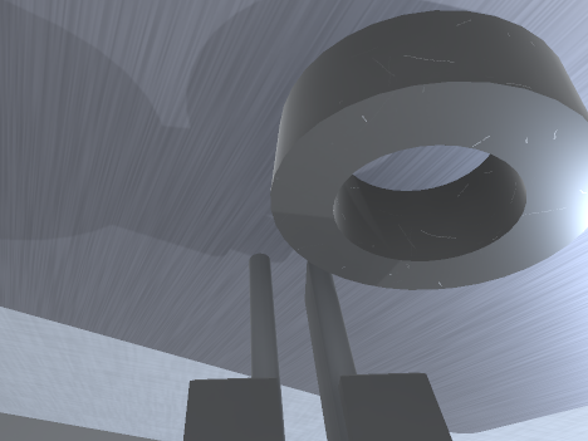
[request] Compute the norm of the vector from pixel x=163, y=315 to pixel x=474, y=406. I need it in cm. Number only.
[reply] 14.3
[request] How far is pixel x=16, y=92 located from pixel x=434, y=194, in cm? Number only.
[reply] 9.3
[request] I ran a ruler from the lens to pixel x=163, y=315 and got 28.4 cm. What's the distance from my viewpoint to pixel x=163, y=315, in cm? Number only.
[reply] 28.4
